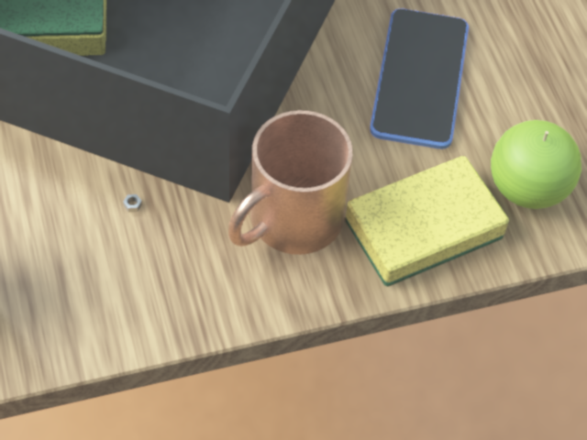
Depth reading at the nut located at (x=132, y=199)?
42.4 inches.
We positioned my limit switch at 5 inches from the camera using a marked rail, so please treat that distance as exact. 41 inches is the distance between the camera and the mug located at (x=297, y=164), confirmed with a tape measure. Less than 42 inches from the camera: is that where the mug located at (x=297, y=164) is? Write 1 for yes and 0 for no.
1
